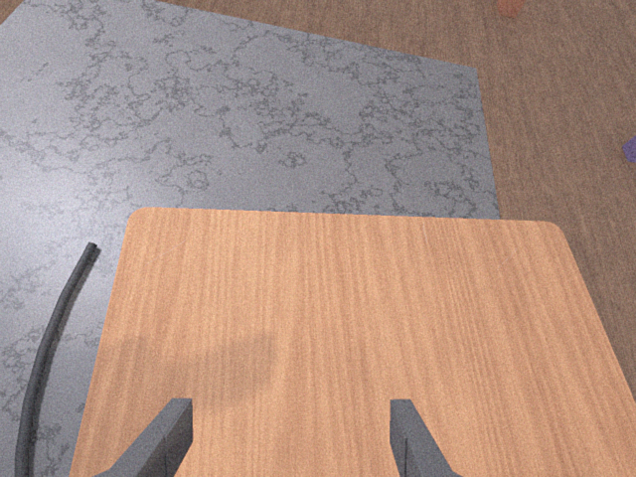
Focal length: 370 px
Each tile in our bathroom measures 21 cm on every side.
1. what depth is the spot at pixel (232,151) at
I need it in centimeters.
About 36.5 centimeters.
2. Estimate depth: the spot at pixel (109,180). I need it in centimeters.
About 33 centimeters.
